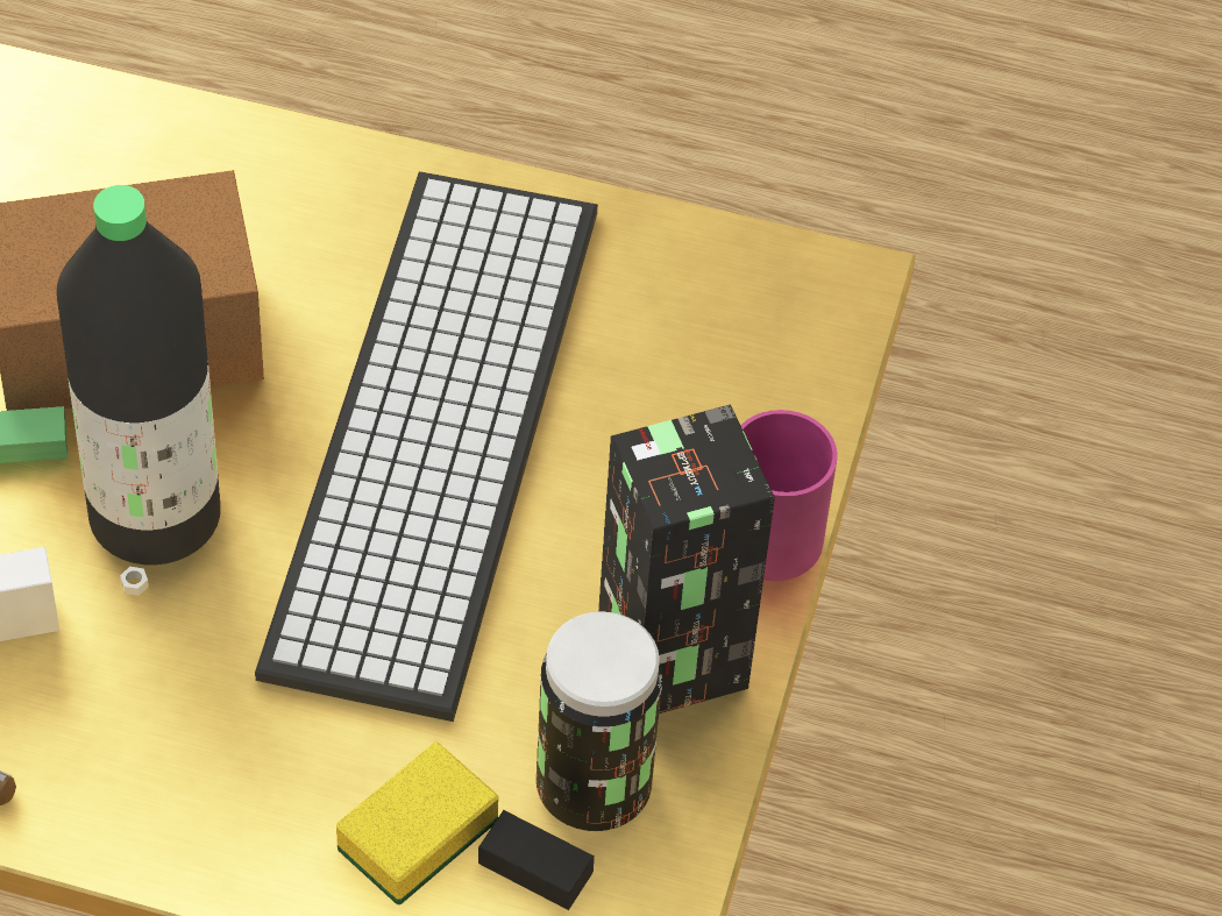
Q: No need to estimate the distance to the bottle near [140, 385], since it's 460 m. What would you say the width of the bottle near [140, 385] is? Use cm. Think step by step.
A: 460 m can't be right, so I'll go by the picture.
Depth ≈ 208.5 cm
Edge pixels: (68, 382), (207, 367)
Size in the image = sqrt((207 - 68)^2 + (382 - 367)^2) = 140 px
Focal length ≈ 3380 px
True size = depth * size in the image / focal length = 208.5 * 140 / 3380 = 8.6 cm
